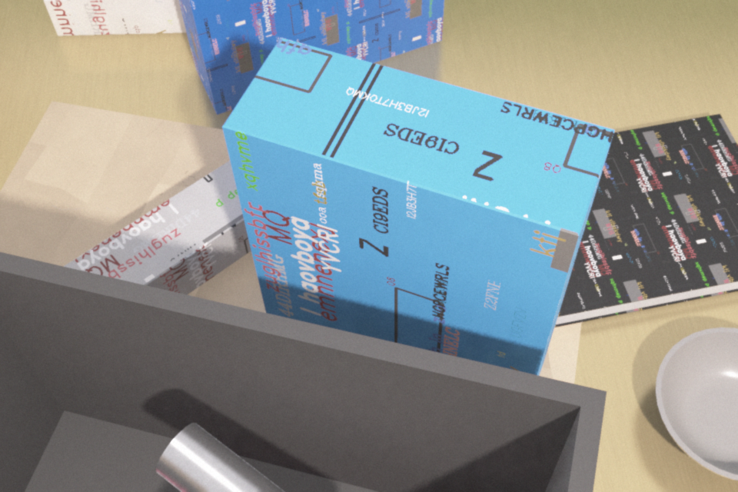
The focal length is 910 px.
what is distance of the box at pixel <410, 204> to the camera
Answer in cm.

The z-distance from the camera to the box at pixel <410, 204> is 38.5 centimeters.

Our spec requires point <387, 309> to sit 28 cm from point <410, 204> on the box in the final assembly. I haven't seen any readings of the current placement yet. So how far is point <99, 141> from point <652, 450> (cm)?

A straight line from point <99, 141> to point <652, 450> would be 43.6 centimeters long.

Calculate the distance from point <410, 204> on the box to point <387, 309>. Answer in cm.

Point <410, 204> on the box and point <387, 309> are 9.7 centimeters apart.

